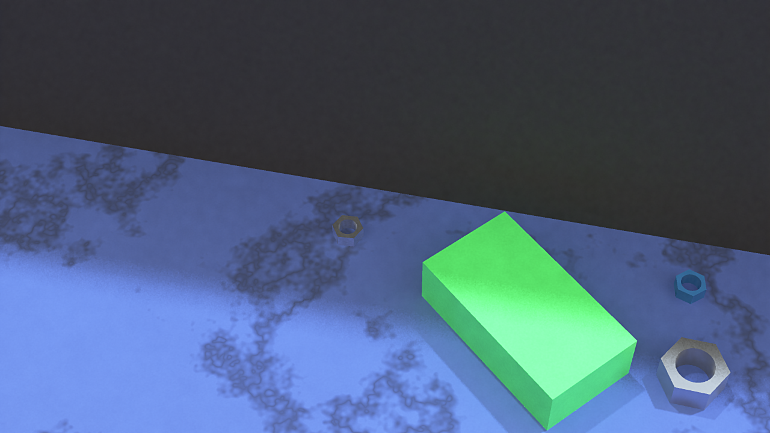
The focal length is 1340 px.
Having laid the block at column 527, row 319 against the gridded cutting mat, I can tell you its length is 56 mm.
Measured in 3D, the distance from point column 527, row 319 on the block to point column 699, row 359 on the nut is 49 mm.
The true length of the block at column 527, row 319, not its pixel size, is 56 mm.
